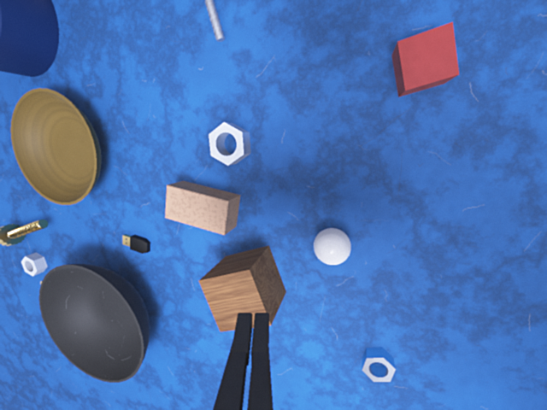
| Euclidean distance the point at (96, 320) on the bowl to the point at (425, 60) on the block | 45.7 centimeters |
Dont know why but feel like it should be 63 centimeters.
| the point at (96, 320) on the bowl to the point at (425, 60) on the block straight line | 45.7 centimeters |
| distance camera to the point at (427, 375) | 24.4 centimeters |
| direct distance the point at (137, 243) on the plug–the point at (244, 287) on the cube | 15.7 centimeters |
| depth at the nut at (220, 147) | 24.1 centimeters |
